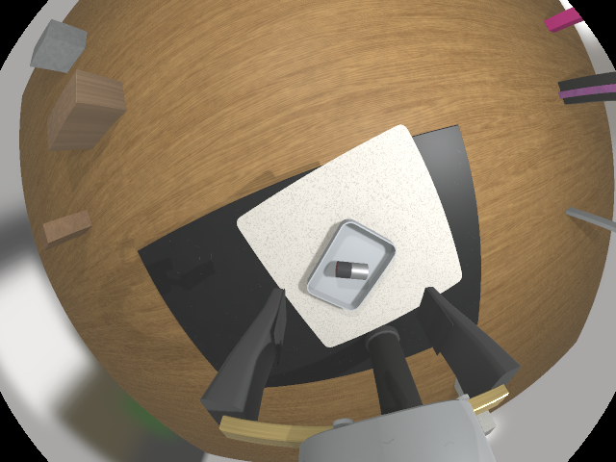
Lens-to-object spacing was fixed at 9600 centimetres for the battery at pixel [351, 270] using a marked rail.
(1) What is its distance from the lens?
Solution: 9600 centimetres can't be right. It looks like about 40.1 centimetres.
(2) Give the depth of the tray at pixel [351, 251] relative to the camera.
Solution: roughly 42.4 centimetres
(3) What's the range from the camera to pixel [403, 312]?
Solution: roughly 46.3 centimetres
